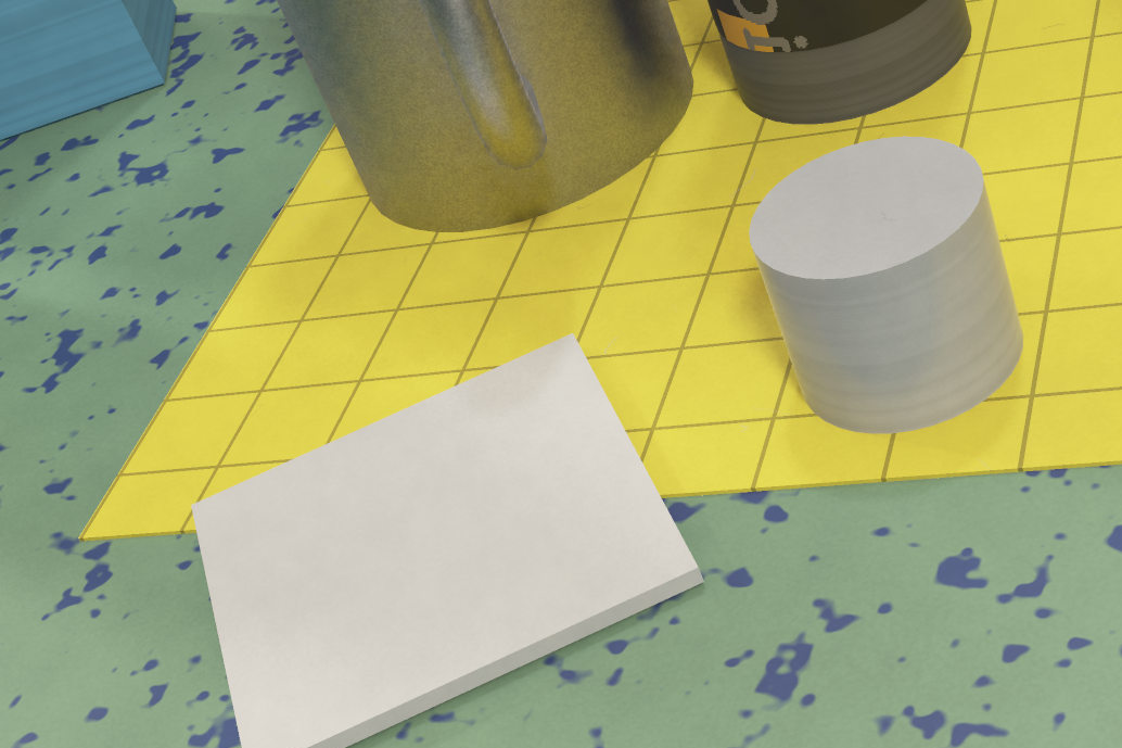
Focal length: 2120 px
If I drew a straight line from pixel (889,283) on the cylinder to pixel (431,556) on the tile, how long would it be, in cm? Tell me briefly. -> Straight line: 7.9 cm.
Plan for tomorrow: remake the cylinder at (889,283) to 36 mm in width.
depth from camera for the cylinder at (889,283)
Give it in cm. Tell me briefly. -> Around 28.8 cm.
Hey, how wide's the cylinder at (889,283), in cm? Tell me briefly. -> Approximately 3.3 cm.
